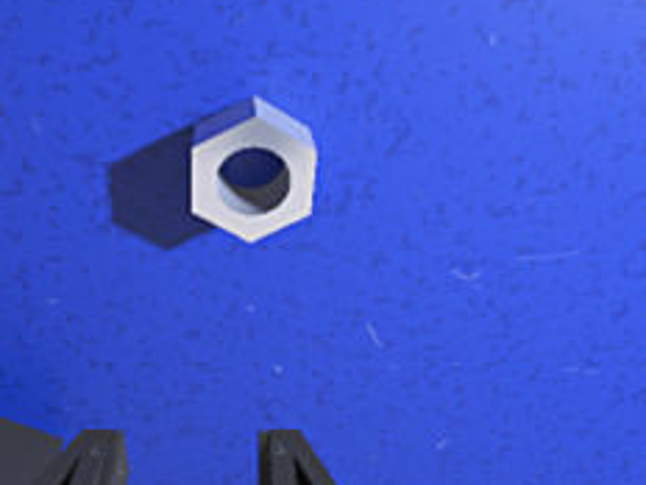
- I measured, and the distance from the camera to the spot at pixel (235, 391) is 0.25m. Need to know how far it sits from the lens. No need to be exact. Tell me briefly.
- 0.25m, as you mentioned.
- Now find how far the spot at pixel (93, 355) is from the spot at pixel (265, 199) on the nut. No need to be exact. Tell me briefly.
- Straight line: 0.1m.
